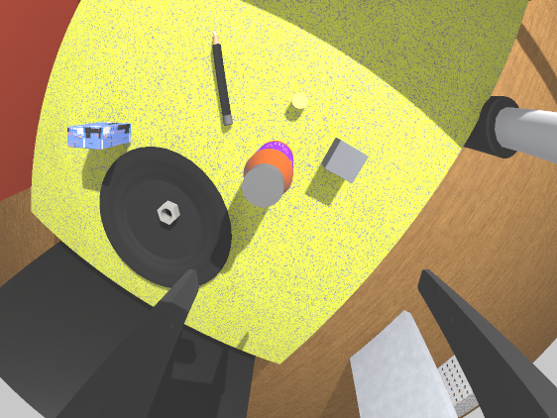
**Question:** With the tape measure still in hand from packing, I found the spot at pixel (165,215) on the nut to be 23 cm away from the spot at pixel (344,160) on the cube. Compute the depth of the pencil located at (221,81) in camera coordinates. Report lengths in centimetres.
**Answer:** 24.2 centimetres from the camera.

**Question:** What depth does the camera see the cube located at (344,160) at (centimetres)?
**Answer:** The depth is 24.2 centimetres.

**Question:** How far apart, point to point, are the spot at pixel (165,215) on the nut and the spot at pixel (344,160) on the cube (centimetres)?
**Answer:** From what you told me, 23 centimetres.

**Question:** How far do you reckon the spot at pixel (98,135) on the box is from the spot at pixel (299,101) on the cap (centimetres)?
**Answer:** I get 22.2 centimetres.

